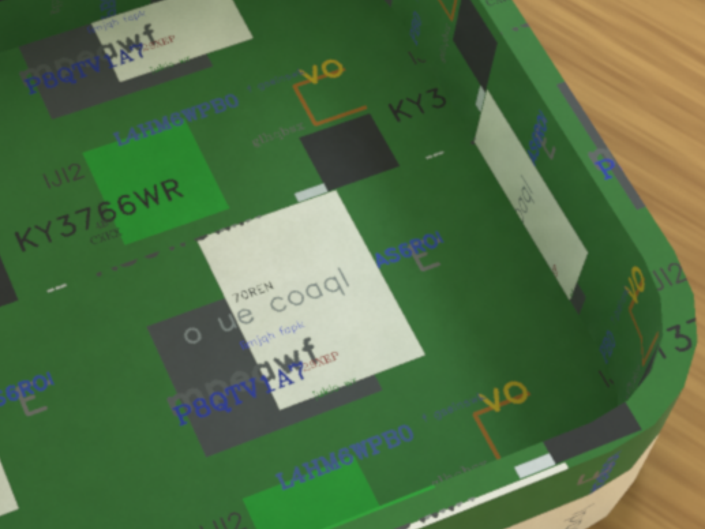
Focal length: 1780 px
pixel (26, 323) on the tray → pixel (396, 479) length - 0.083 metres
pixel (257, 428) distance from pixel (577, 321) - 0.072 metres
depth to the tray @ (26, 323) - 0.368 metres
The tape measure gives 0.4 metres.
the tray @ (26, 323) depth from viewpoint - 0.4 metres
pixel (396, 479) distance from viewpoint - 0.388 metres
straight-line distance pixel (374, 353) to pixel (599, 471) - 0.067 metres
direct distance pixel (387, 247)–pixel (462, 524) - 0.09 metres
